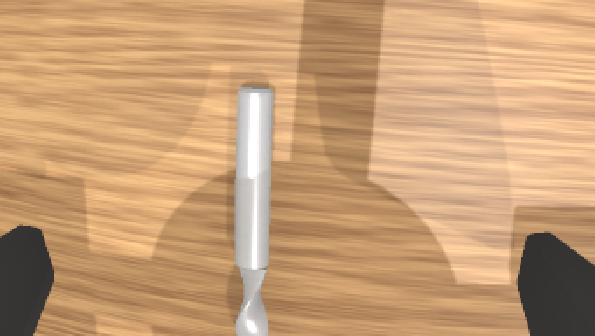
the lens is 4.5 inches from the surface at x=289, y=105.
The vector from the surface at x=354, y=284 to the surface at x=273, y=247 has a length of 0.7 inches.
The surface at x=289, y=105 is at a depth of 4.5 inches.
